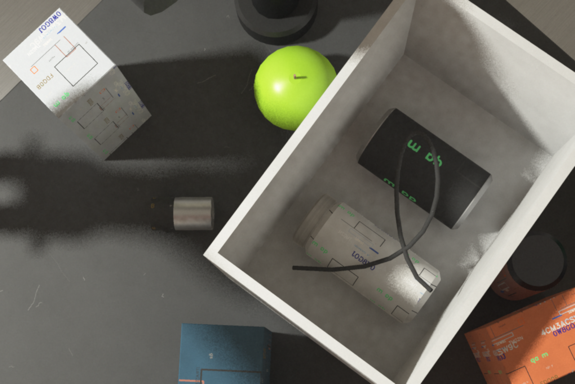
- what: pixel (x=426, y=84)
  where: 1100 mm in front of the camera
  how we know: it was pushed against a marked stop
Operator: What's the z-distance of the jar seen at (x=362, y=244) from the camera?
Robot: Roughly 1016 mm.
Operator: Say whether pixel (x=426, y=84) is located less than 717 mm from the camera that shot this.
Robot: No.
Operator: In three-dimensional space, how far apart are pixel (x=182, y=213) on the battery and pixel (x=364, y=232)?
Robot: Roughly 178 mm.
